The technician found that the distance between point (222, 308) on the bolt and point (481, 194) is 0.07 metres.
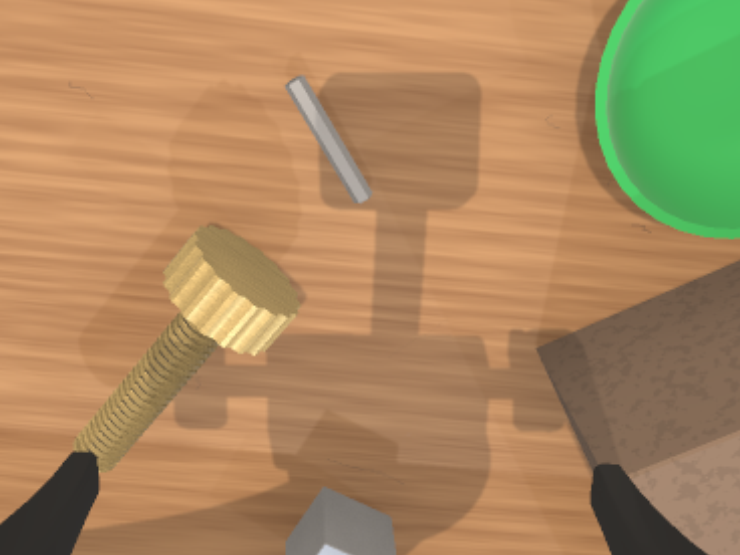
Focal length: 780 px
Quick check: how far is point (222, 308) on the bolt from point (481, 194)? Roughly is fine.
0.07 metres
